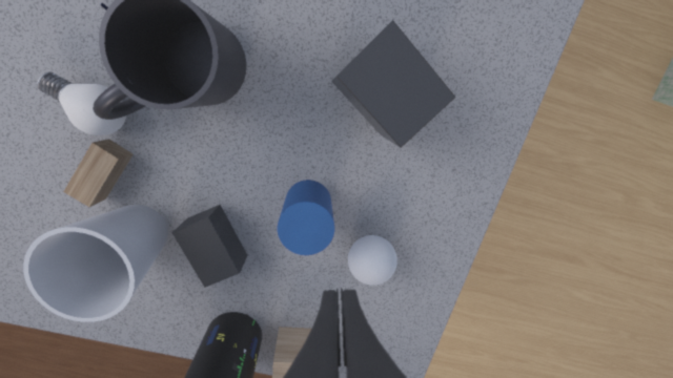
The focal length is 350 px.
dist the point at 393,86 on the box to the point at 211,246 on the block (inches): 7.3
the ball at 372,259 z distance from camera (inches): 11.2
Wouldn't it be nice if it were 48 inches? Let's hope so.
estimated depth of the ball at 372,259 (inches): 11.2
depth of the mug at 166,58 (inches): 10.7
